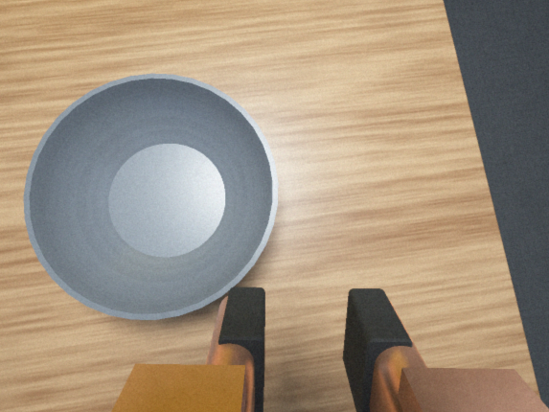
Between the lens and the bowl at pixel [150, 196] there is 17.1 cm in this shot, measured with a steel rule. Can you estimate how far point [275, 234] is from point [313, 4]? 13.5 cm
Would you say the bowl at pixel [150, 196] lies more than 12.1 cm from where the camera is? yes
